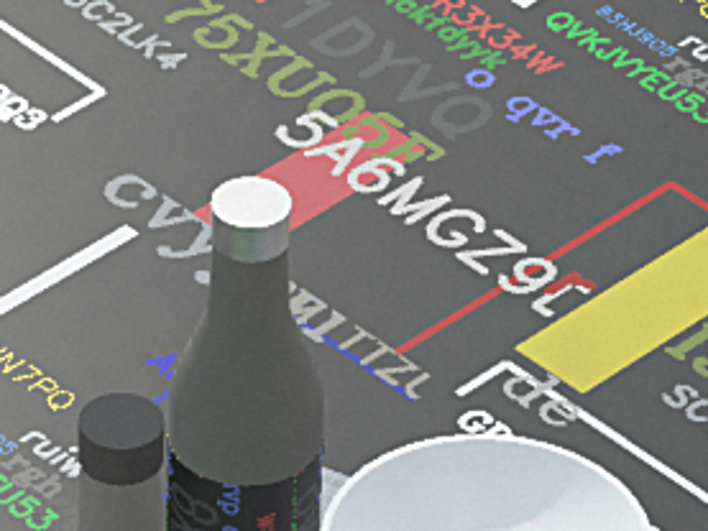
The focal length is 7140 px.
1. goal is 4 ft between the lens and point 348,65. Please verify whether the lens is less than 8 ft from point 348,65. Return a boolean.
False
